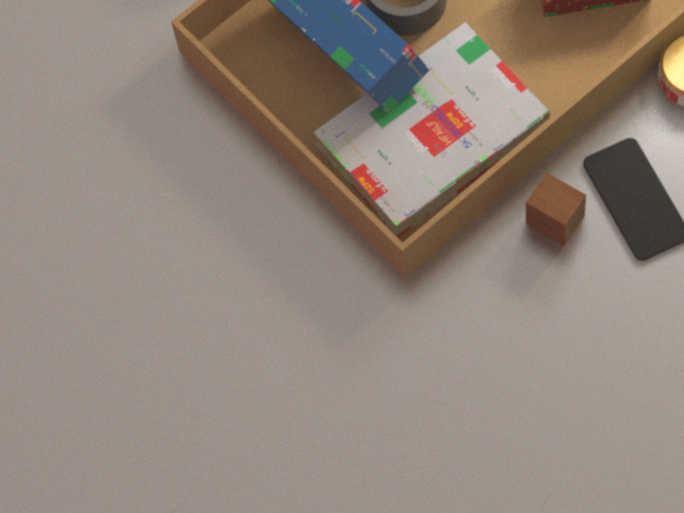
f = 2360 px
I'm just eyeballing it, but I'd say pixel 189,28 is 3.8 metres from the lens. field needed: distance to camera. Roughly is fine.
Looks like 2.8 metres.
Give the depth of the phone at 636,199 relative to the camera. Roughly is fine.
Around 2.7 metres.
